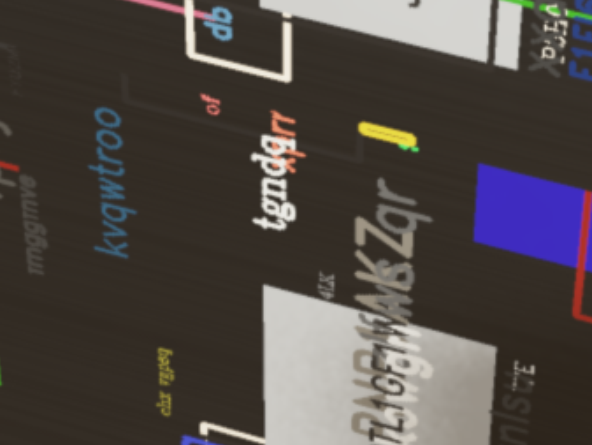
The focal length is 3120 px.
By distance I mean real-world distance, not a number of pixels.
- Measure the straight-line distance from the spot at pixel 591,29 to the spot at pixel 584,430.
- 5.4 cm
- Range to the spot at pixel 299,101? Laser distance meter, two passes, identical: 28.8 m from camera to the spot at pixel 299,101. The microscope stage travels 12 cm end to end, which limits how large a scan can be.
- I think there's been a mix-up: it looks like 28.8 cm, not 28.8 m.
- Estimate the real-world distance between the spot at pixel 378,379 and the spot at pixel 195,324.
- 2 cm
